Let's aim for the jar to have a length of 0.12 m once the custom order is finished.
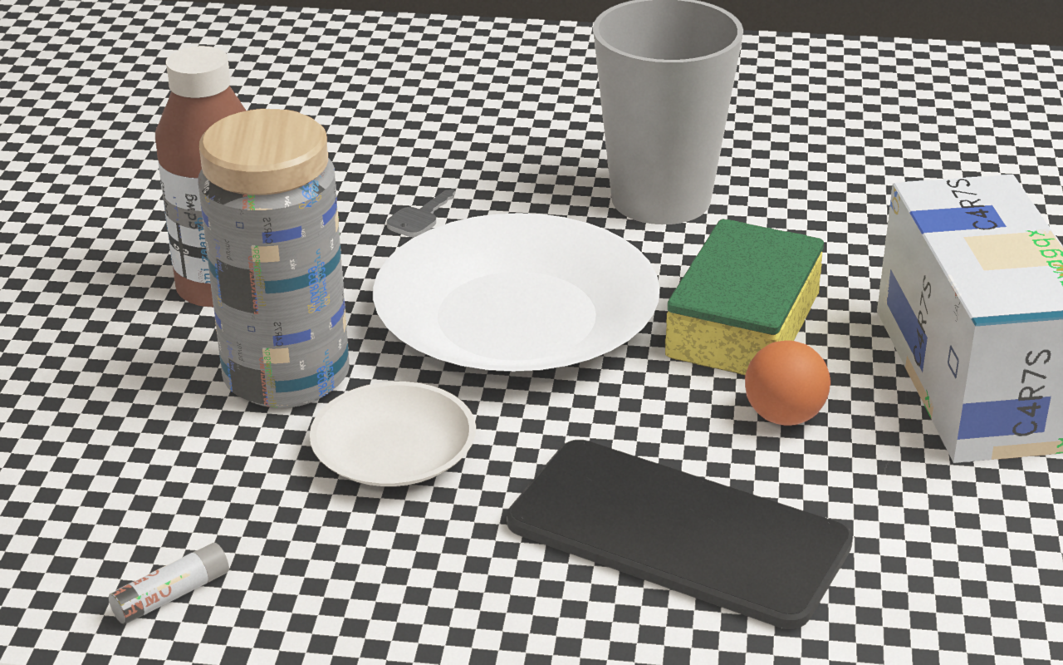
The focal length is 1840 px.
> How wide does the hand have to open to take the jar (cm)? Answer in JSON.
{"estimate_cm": 6.1}
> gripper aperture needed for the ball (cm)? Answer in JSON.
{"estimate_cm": 3.9}
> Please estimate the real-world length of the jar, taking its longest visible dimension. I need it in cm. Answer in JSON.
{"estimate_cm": 14.1}
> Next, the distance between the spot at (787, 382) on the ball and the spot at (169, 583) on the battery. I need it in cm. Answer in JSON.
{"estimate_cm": 29.1}
